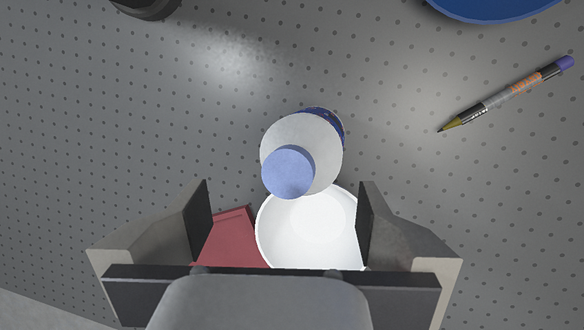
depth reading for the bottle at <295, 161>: 15.6 cm
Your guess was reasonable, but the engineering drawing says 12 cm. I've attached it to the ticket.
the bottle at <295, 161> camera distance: 12 cm
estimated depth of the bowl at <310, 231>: 24.9 cm
